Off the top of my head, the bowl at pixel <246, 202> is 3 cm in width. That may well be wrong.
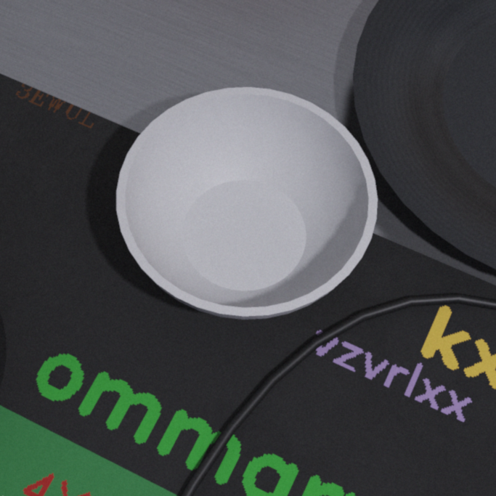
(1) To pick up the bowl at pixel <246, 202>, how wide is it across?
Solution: 8.8 cm
